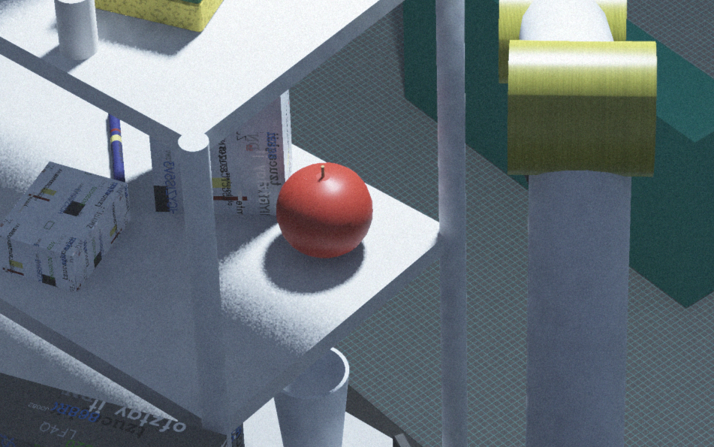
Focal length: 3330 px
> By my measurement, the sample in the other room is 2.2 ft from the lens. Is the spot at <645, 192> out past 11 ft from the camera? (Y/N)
Y
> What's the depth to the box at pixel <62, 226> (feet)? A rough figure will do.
Looks like 8 ft.
